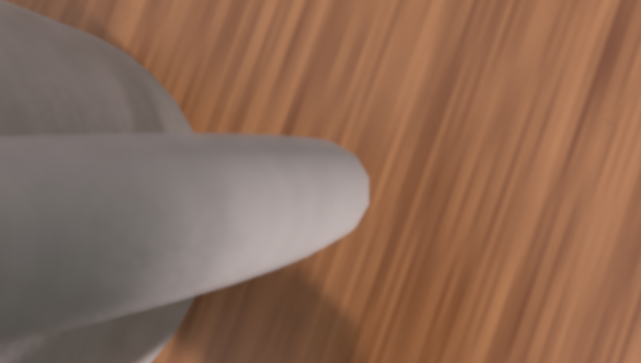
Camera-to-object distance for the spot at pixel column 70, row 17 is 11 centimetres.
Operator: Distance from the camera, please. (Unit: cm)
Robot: The answer is 11 centimetres.
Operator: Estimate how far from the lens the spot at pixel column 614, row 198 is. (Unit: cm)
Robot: The depth is 9.5 centimetres.
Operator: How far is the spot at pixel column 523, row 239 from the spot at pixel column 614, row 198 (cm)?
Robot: Straight line: 1.6 centimetres.
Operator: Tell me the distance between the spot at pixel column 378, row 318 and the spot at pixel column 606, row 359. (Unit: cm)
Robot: I get 3.7 centimetres.
